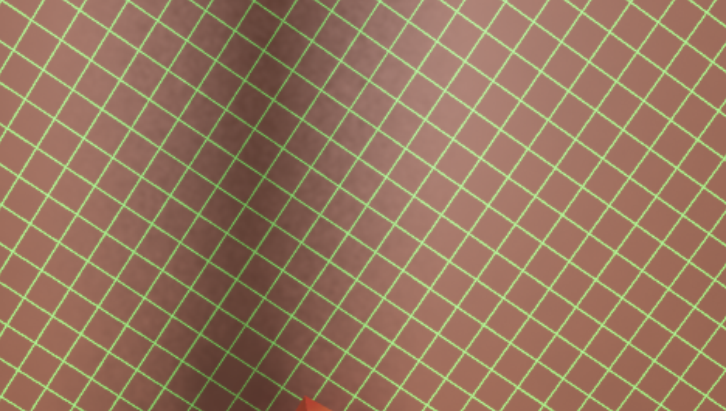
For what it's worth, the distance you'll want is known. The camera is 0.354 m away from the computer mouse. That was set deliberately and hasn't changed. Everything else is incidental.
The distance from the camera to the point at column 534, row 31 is 0.215 m.
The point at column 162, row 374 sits 0.199 m from the camera.
